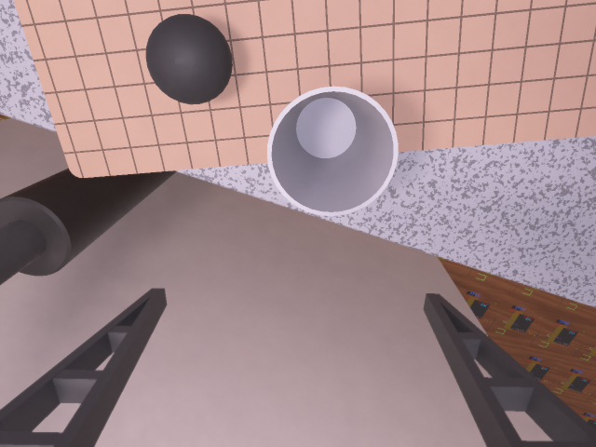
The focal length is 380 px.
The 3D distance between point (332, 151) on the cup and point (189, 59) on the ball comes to 14.9 cm.
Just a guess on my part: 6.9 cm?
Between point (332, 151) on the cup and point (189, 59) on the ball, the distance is 14.9 cm.
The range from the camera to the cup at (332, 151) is 36.4 cm.
